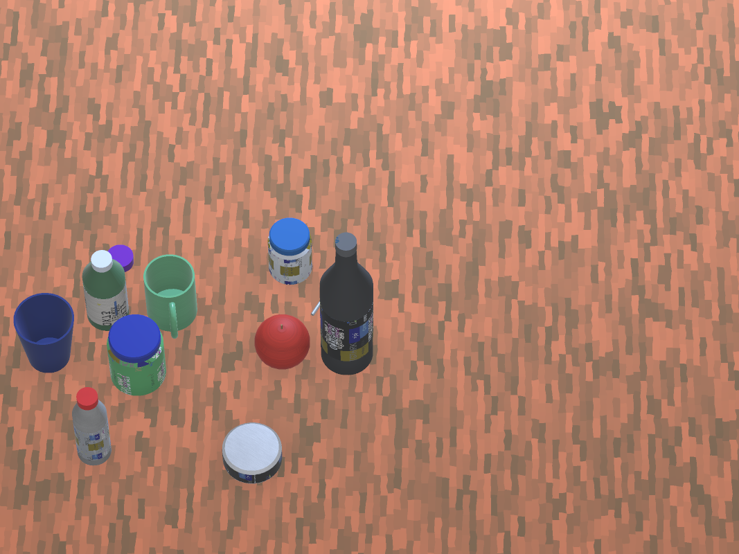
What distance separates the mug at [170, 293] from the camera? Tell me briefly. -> Maybe 5.13 metres.
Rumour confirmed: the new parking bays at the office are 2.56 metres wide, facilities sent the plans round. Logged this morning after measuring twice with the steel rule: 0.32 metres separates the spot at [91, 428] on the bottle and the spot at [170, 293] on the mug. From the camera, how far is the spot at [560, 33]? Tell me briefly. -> That's 5.38 metres.
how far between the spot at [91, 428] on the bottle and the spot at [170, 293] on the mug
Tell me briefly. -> Straight line: 0.32 metres.
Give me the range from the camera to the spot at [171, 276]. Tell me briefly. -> 5.1 metres from the camera.
